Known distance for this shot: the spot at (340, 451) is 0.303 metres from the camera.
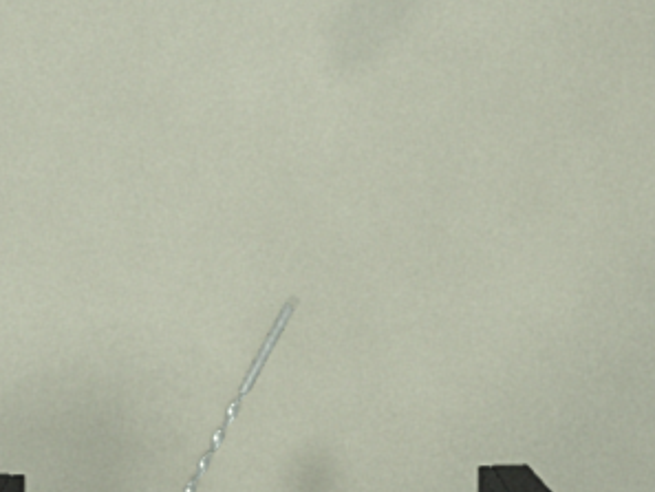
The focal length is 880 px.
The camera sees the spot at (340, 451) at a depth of 0.303 metres.
